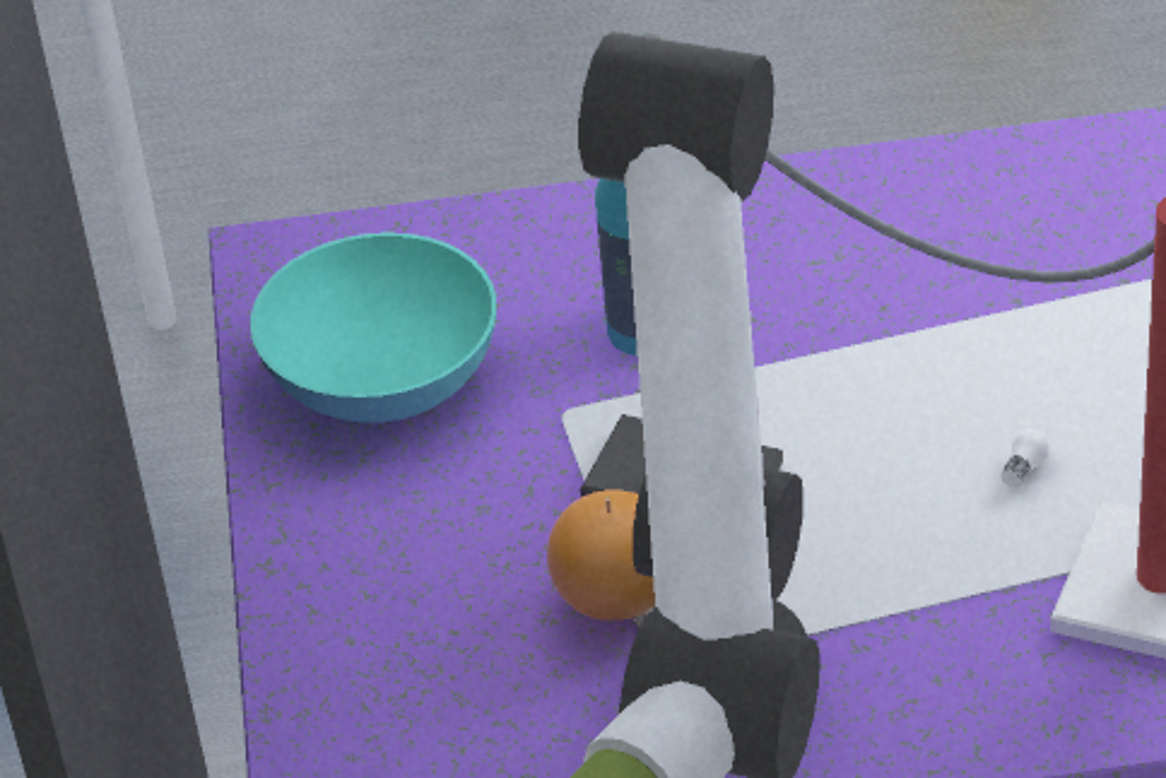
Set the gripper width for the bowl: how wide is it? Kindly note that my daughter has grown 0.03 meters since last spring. Maybe 0.15 meters.
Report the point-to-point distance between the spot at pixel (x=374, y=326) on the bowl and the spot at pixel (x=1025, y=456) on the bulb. approx 0.42 meters
